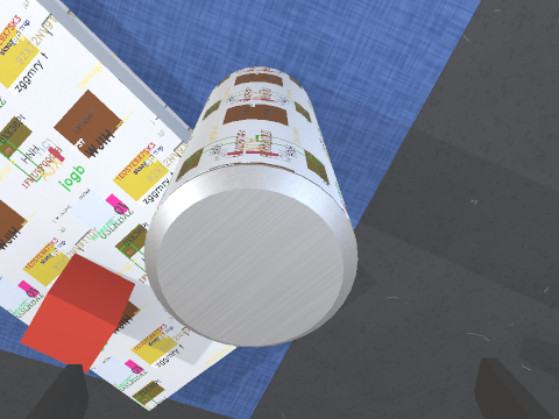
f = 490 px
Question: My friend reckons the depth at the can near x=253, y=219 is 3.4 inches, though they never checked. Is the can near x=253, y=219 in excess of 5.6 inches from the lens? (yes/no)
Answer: No.

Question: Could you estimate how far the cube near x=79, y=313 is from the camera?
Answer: The camera is separated from the cube near x=79, y=313 by 8.5 inches.

